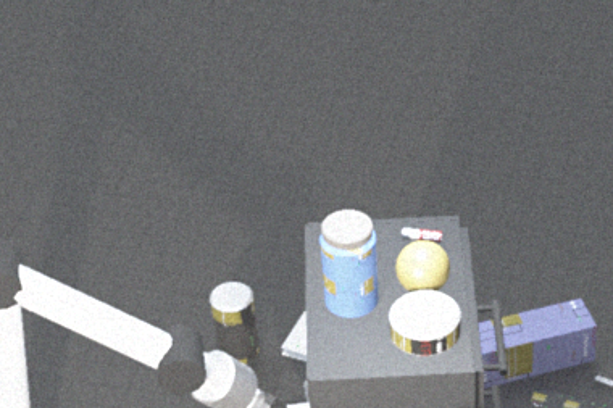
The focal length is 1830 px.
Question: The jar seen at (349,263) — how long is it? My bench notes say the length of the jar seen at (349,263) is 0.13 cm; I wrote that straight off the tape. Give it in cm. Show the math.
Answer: 0.13 cm can't be right, so I'll go by the picture.
Depth ≈ 219.0 cm
Edges: (345, 210), (352, 316)
Size in the image = √((352 − 345)² + (316 − 210)²) = 106 px
Physical size = depth × size in the image ÷ focal length = 219.0 × 106 ÷ 1830 = 12.7 cm
